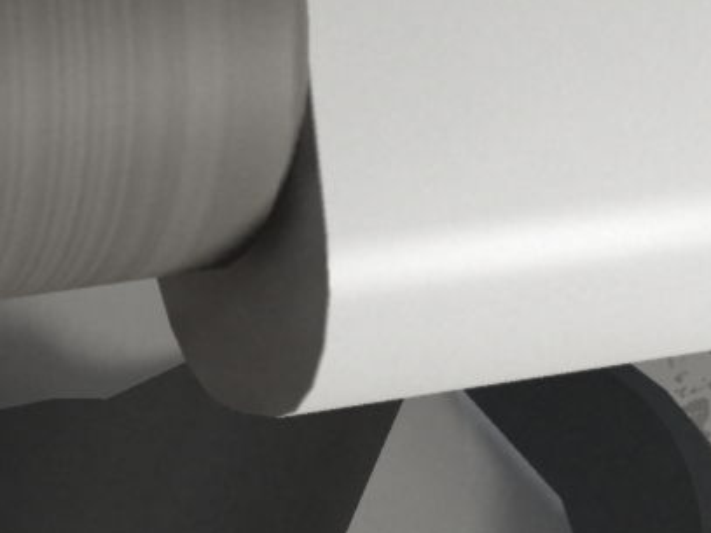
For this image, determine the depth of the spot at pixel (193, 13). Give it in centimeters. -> 51 cm
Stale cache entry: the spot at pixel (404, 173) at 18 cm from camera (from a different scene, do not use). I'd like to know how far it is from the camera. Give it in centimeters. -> 52 cm
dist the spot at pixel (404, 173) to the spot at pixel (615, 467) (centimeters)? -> 45 cm
